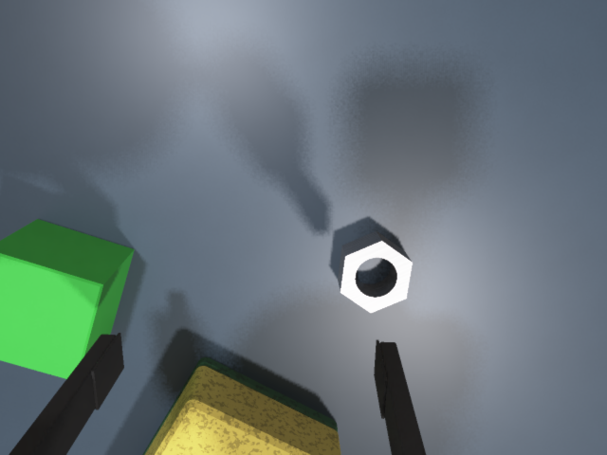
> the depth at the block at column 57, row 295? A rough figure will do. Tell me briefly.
It's 18 cm away.
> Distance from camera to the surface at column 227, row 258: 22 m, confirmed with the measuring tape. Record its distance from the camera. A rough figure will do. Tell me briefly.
22 m can't be right. It looks like about 22 cm.
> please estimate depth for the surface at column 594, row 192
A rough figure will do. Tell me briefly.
The camera is 21 cm from the surface at column 594, row 192.
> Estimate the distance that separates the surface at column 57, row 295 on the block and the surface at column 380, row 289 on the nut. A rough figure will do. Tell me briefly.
About 12 cm apart.
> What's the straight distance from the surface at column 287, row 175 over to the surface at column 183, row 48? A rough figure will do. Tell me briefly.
That's roughly 6 cm.
